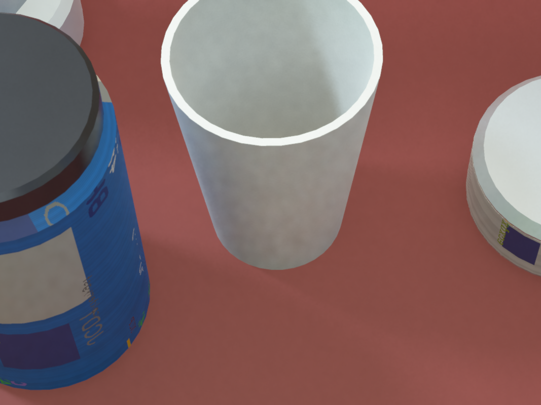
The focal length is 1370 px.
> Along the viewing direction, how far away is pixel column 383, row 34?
Approximately 621 millimetres
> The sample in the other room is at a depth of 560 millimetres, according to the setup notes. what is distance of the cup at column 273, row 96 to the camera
Approximately 551 millimetres
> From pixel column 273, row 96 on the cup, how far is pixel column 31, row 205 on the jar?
Approximately 154 millimetres
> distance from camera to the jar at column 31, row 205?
Approximately 424 millimetres
